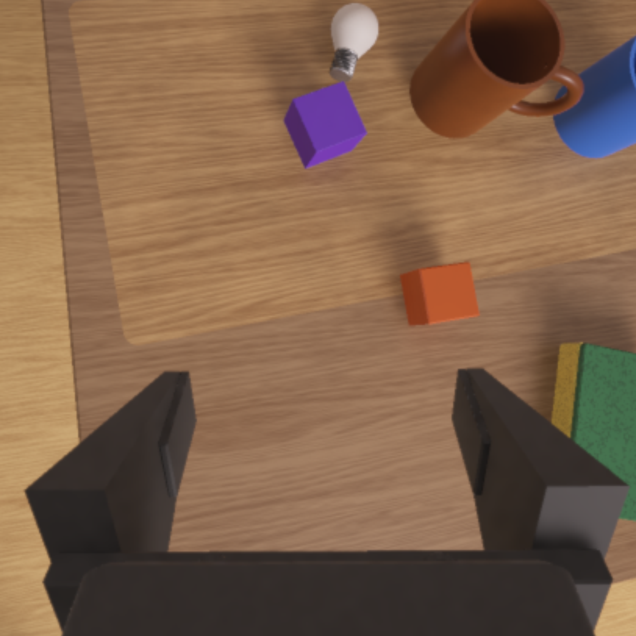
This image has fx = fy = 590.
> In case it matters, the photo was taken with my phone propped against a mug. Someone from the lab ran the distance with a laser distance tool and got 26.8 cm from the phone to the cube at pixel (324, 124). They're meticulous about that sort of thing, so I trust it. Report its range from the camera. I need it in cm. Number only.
26.8
